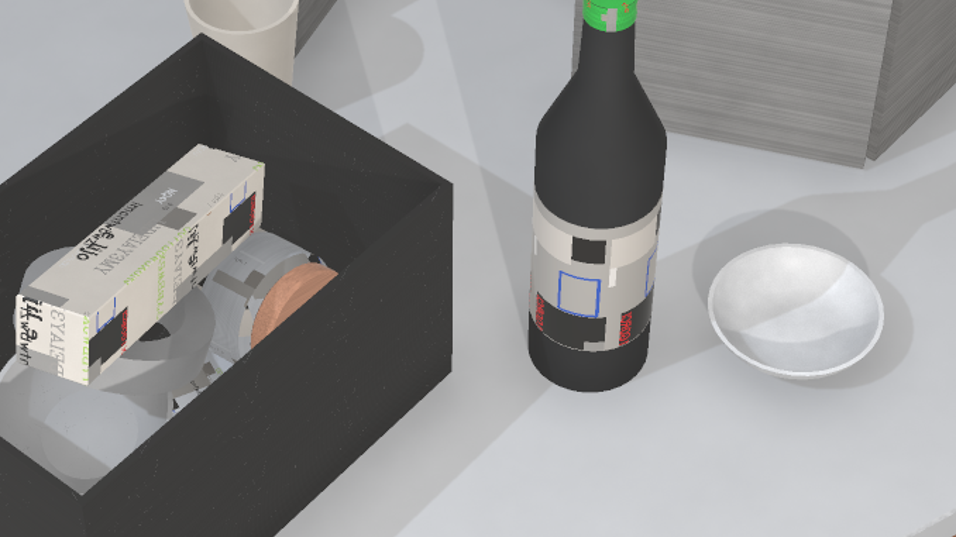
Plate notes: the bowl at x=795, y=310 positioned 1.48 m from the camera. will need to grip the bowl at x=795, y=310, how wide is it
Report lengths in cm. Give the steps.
Depth = 148.0 cm (as stated)
Opposite edges: (708, 311), (883, 311)
Span in pixels = 883 - 708 = 175 px
Focal length: about 2550 px
True span = depth * span in pixels / focal length = 148.0 * 175 / 2550 = 10.2 cm
